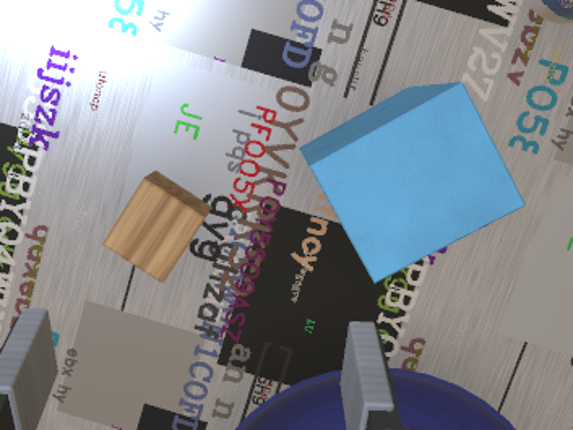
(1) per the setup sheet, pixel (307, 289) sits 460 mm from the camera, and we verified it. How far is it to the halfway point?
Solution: 230 mm
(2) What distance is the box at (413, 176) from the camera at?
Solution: 321 mm
